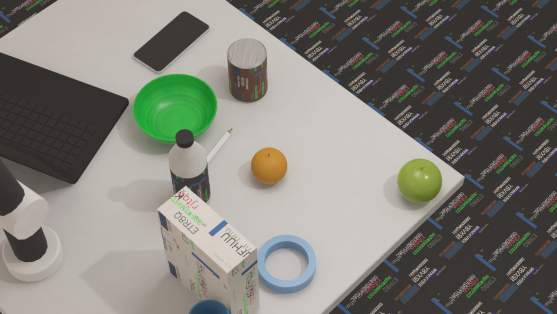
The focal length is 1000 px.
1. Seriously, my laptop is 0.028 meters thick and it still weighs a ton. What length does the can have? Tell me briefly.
Along its longest axis, the can measures 0.12 meters.
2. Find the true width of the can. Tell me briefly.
Edge to edge, the can spans 0.07 meters.
